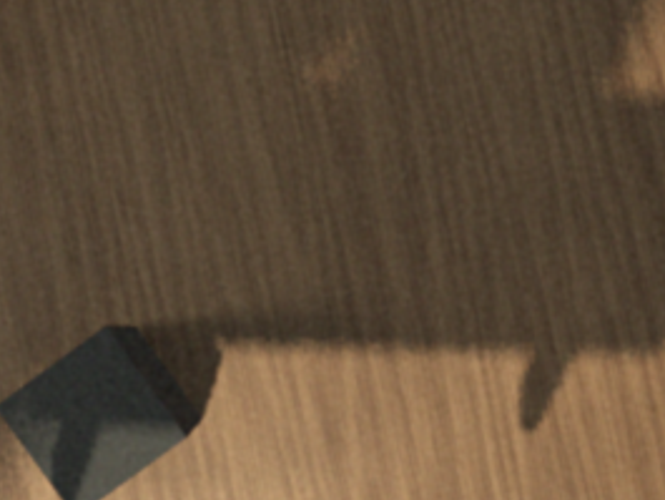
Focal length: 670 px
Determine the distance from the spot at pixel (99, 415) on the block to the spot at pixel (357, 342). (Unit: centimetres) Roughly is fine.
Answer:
7
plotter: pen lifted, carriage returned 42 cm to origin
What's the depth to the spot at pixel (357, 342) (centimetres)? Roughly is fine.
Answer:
17
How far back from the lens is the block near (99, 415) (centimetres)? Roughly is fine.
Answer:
14
